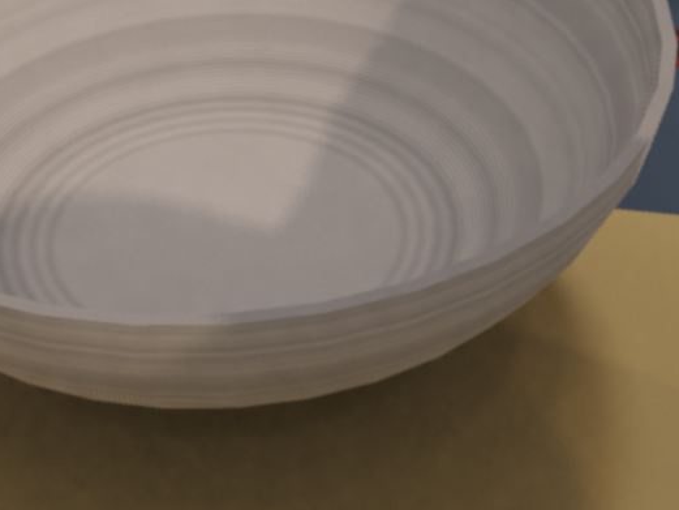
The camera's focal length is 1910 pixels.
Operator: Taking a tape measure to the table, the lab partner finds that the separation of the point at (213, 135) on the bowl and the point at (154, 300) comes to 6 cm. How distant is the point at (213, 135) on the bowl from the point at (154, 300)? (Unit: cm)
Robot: 6 cm.
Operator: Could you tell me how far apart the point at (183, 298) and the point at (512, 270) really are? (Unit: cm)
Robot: 9 cm.
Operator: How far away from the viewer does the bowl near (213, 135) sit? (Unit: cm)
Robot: 44 cm.
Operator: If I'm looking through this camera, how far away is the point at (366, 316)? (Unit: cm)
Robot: 32 cm.
